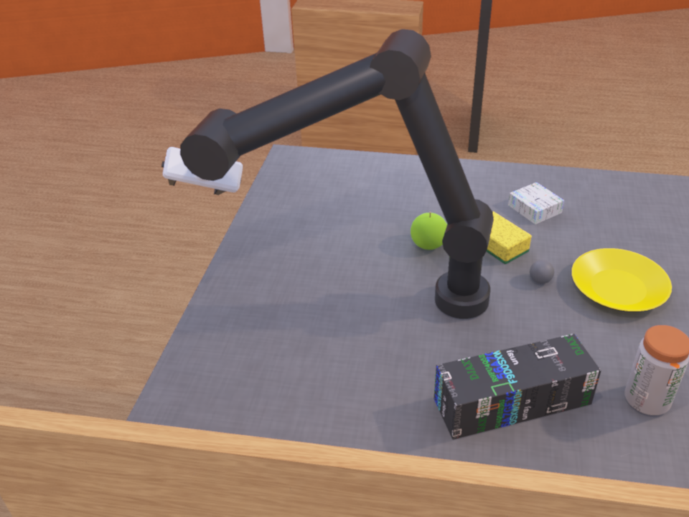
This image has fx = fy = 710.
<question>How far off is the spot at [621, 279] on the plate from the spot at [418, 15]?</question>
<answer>Close to 1790 mm.</answer>
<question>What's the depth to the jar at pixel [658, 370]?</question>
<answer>The jar at pixel [658, 370] sits about 874 mm away.</answer>
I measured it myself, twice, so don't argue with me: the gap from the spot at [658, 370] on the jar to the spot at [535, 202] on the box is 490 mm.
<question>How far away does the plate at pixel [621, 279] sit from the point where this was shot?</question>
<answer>The depth is 1179 mm.</answer>
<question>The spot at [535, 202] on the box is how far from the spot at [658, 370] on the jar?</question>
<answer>I'll go with the given 490 mm.</answer>
